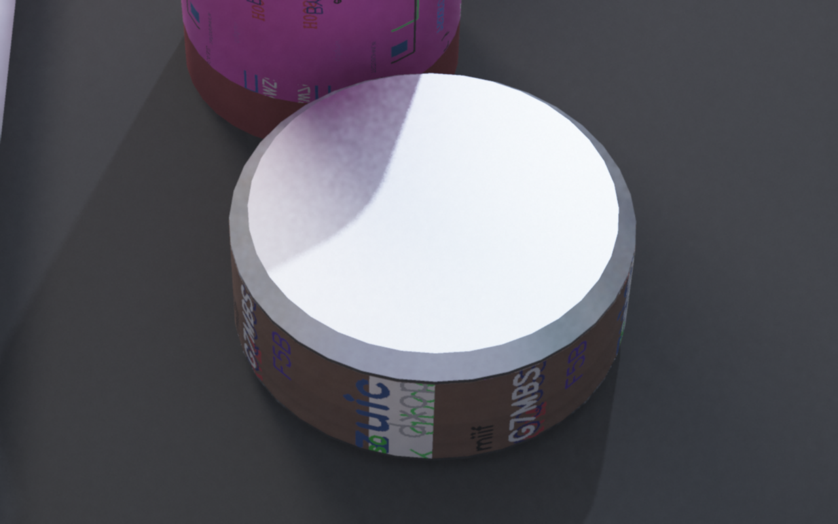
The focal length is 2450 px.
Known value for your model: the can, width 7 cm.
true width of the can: 7 cm
